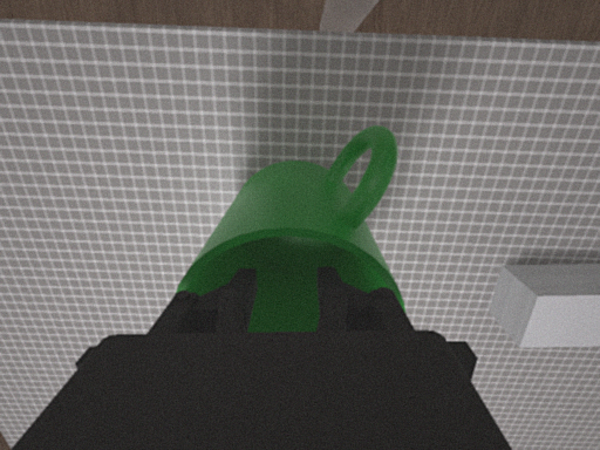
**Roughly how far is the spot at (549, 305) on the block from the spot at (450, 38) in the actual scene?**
~6.9 inches.

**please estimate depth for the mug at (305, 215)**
~4.1 inches.

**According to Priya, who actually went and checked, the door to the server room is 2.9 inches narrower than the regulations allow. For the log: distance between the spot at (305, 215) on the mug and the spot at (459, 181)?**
~5.5 inches.

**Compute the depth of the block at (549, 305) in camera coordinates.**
~7.4 inches.

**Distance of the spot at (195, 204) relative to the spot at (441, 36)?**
~7.1 inches.

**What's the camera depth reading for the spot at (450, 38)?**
~6.4 inches.

